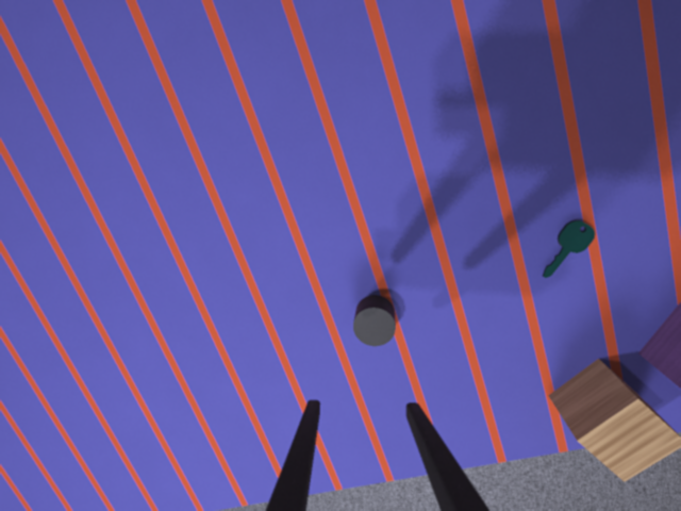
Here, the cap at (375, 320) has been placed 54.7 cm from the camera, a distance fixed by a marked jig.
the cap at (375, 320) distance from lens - 54.7 cm
